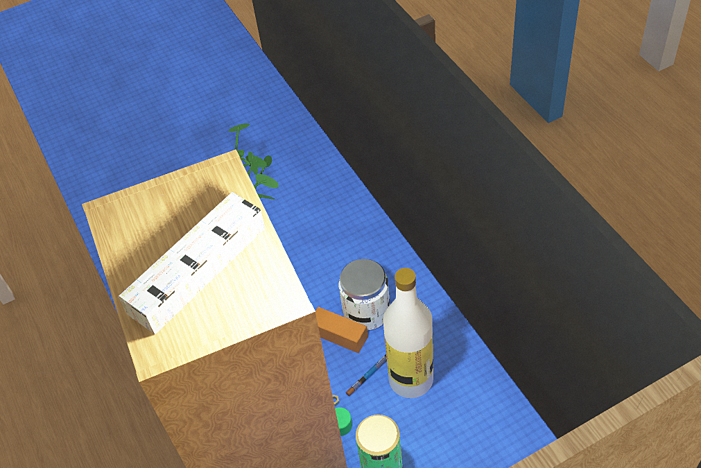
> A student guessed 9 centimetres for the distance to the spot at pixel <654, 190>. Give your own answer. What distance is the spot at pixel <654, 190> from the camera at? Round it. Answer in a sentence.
Along the camera's viewing axis, the spot at pixel <654, 190> is 292 centimetres out.
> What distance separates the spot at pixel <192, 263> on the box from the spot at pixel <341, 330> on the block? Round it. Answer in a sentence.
Measured in 3D, the distance from the spot at pixel <192, 263> on the box to the spot at pixel <341, 330> on the block is 55 centimetres.
